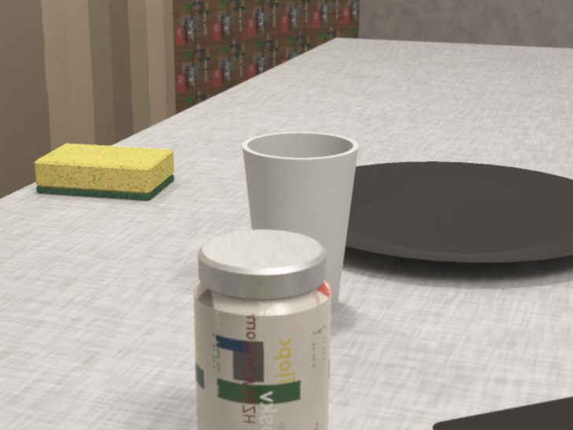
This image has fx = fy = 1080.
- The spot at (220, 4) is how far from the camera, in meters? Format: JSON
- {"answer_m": 4.582}
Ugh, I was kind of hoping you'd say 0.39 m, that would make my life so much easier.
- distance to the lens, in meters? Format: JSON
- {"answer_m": 4.582}
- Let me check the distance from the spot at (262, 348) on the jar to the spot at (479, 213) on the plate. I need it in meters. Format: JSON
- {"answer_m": 0.441}
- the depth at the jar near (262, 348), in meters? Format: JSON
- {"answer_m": 0.467}
